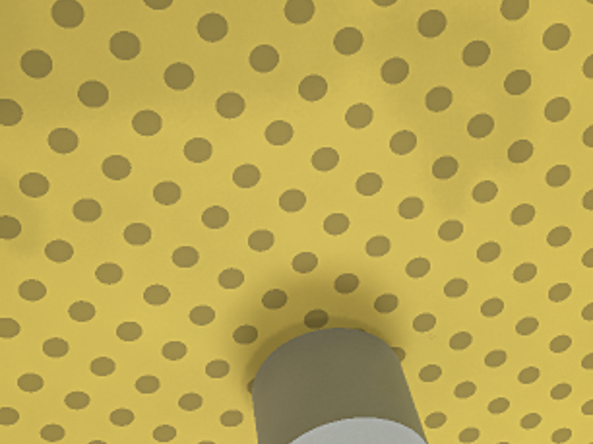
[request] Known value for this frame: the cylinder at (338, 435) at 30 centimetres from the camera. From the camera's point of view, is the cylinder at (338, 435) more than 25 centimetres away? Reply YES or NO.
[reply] YES
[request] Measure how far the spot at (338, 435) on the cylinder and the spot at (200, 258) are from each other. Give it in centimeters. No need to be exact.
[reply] 8 centimetres
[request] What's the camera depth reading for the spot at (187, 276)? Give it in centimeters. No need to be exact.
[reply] 31 centimetres
